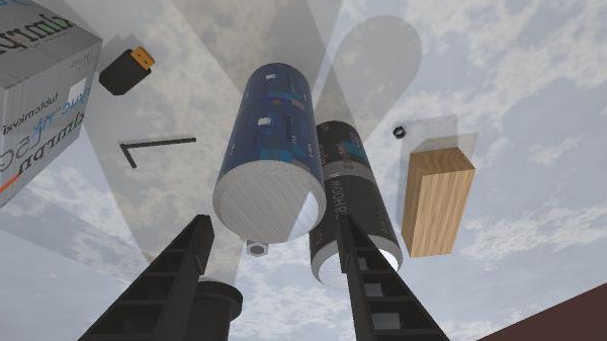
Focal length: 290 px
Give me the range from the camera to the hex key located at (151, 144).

25.9 centimeters.

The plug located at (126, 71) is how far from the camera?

21.3 centimeters.

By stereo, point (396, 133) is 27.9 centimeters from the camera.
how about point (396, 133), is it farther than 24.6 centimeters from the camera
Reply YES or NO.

YES.

